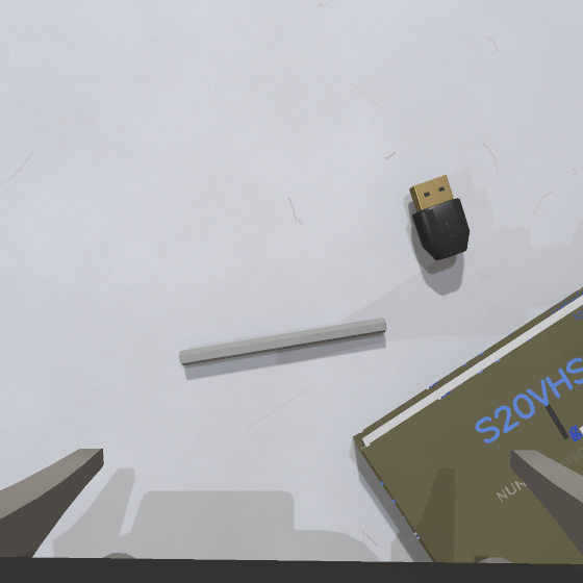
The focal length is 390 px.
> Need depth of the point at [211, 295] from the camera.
13.4 cm.
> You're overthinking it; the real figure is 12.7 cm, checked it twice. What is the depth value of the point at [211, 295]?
12.7 cm.
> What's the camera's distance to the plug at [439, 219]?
11.8 cm.
